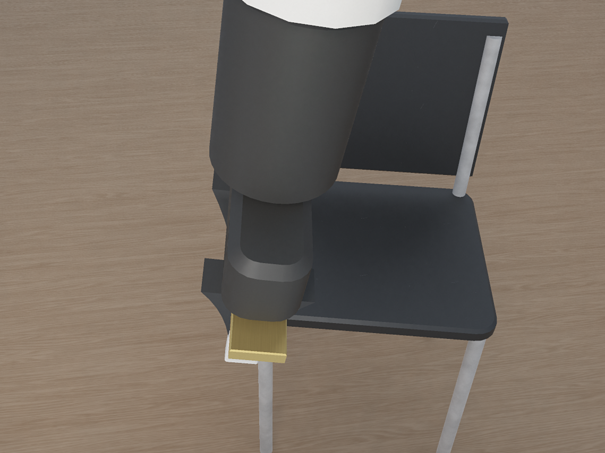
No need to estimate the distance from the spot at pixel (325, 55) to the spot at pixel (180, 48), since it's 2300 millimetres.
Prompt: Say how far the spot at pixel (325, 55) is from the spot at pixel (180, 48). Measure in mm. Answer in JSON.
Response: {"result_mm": 2300}

